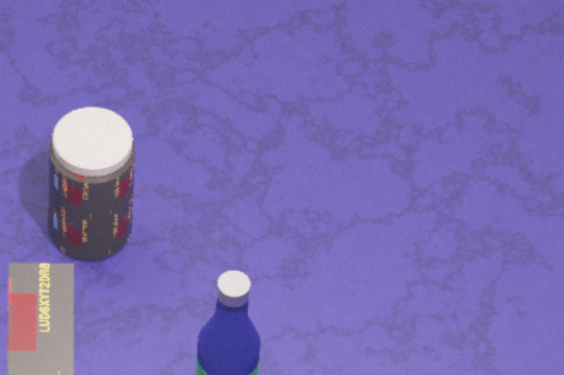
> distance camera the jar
3.68 meters.
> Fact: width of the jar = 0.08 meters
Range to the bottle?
3.47 meters.
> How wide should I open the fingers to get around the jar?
0.08 meters.
